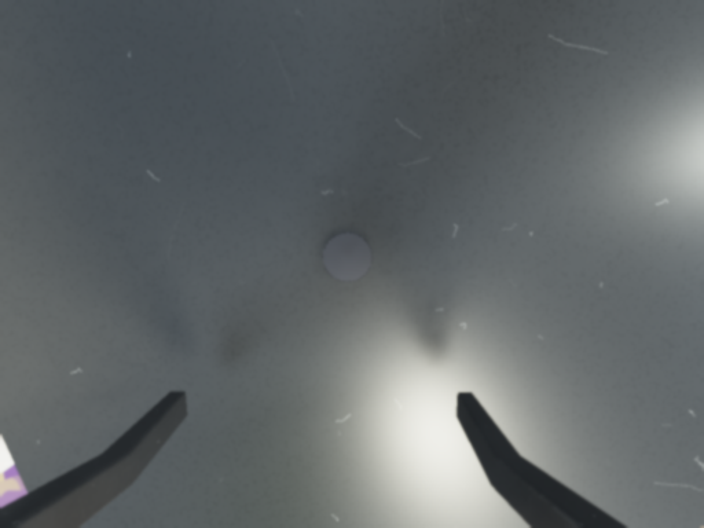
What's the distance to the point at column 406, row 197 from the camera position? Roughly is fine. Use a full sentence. Measured from the camera, the point at column 406, row 197 is 12 centimeters away.
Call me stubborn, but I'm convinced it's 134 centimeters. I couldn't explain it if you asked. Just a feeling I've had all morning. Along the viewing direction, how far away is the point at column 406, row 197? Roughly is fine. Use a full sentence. The point at column 406, row 197 has a depth from the camera of 12 centimeters.
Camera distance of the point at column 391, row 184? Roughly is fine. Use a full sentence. The distance from the camera to the point at column 391, row 184 is 12 centimeters.
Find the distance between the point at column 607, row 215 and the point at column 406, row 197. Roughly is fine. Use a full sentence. In the real scene, the point at column 607, row 215 and the point at column 406, row 197 are separated by 7 centimeters, point to point.
